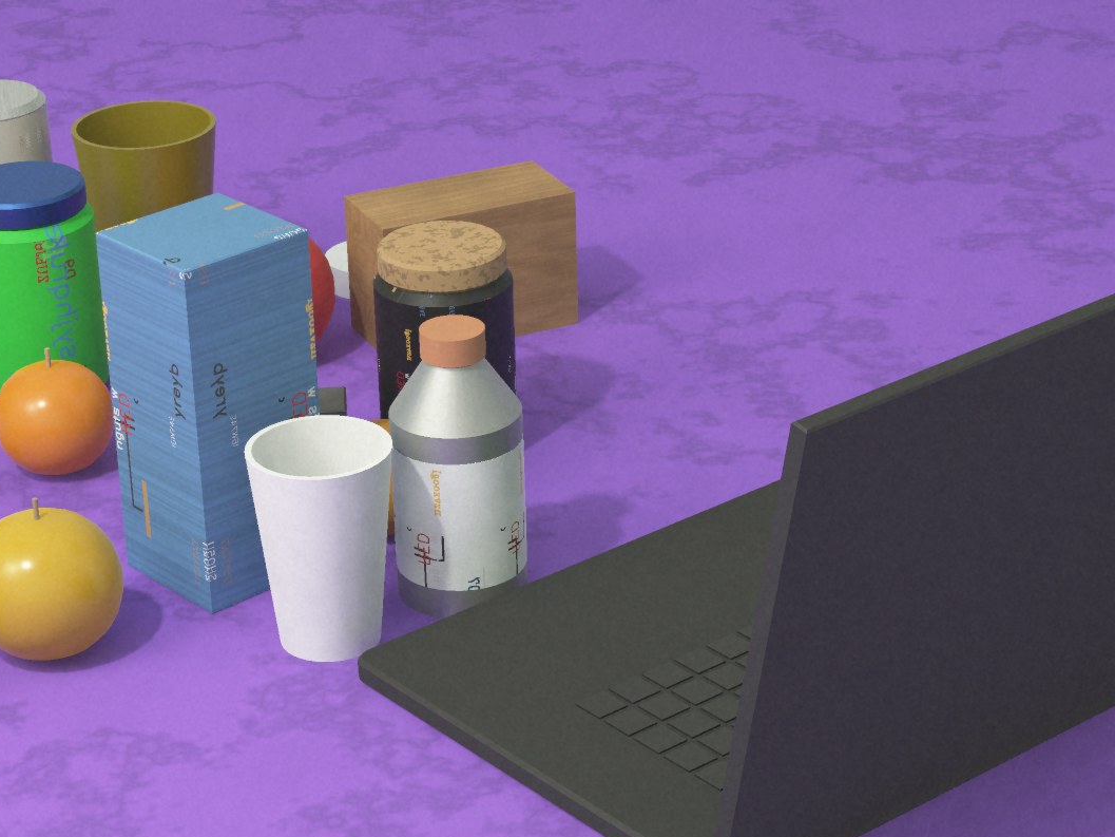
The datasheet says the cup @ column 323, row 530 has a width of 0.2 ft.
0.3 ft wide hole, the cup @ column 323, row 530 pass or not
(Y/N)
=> Y.
